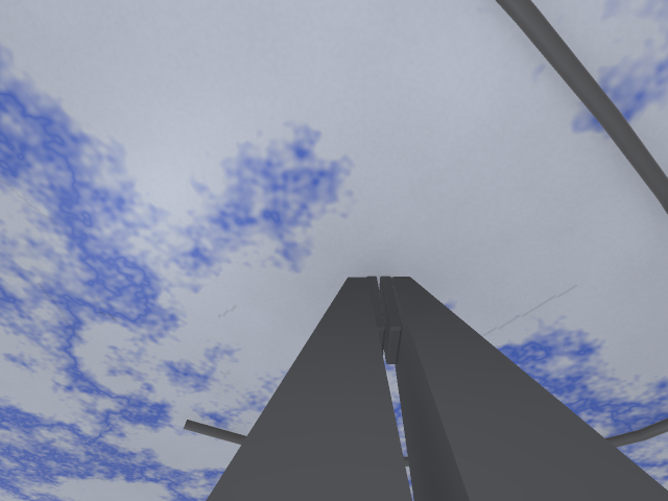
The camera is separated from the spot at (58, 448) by 13.8 cm.
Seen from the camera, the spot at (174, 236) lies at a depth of 7.9 cm.
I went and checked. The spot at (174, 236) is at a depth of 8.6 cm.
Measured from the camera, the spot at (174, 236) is 8.6 cm away.
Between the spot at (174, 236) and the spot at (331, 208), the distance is 3.9 cm.
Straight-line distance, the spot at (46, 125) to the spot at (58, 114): 0.4 cm.
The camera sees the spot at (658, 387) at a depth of 10.8 cm.
